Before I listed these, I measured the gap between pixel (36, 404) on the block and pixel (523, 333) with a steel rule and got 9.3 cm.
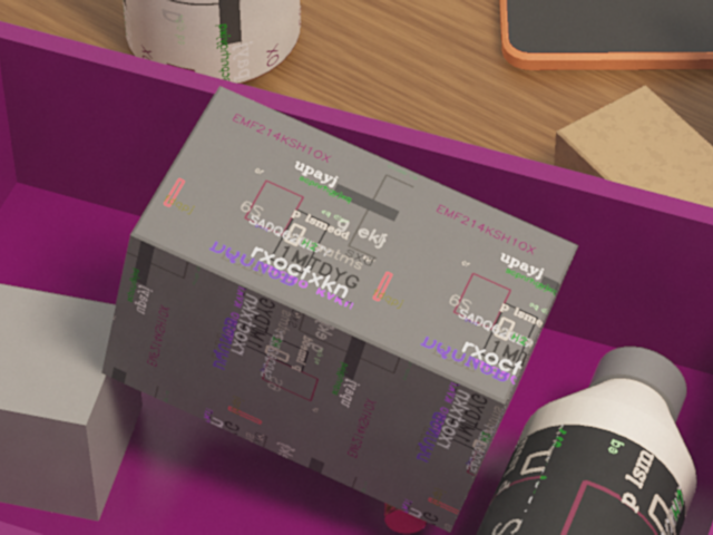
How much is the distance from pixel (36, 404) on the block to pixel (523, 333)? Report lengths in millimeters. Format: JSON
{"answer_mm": 93}

